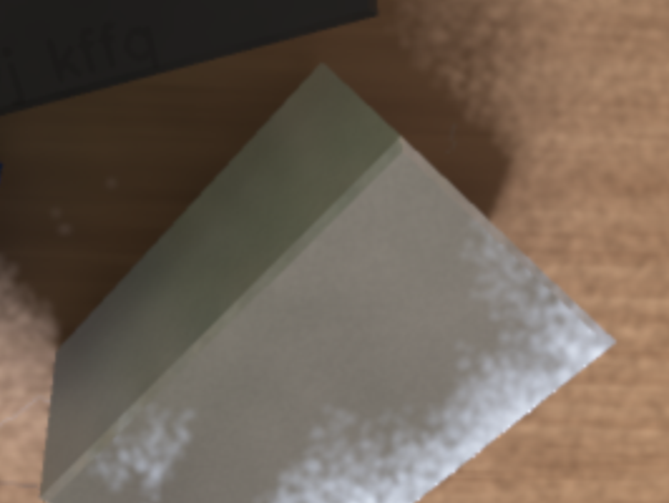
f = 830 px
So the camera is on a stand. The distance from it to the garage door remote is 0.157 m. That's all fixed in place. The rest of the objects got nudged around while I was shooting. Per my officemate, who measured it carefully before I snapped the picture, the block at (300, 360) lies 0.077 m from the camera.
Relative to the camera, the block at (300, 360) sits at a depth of 0.077 m.
